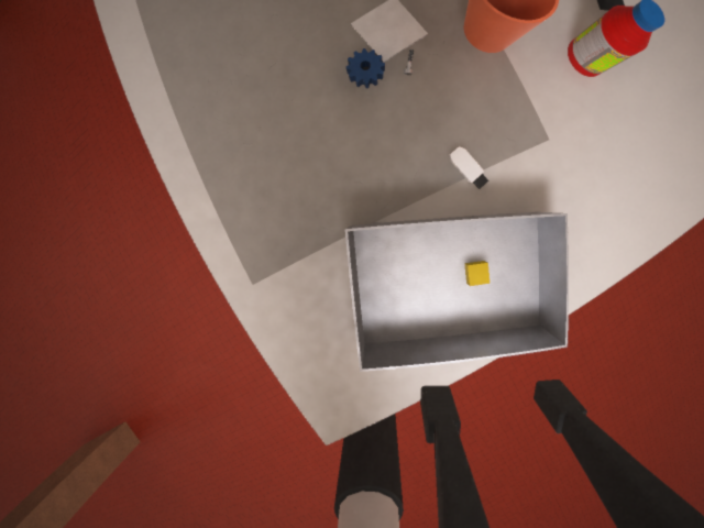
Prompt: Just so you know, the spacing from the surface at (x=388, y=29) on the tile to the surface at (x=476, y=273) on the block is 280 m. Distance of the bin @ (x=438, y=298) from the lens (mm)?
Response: Around 409 millimeters

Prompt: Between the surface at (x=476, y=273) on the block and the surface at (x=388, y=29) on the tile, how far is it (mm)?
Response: I think there's been a mix-up: it looks like 278 millimeters, not 280 m.

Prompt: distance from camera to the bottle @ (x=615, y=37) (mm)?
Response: Around 269 millimeters

